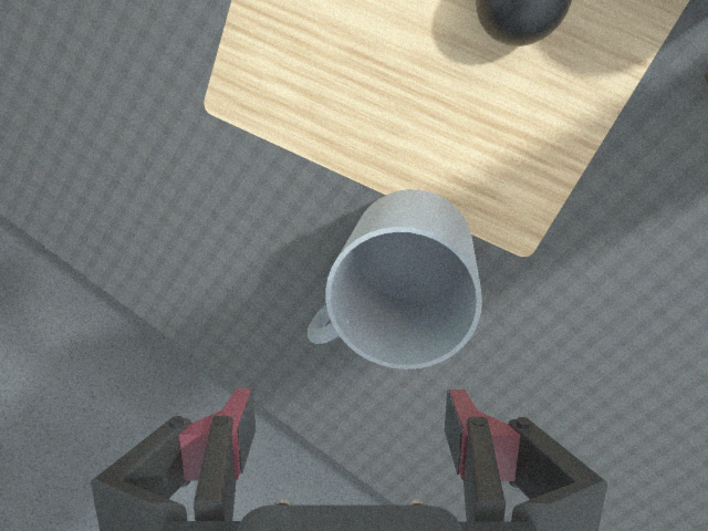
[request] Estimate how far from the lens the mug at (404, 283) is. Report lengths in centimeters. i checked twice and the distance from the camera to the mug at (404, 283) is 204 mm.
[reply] 20.4 centimeters
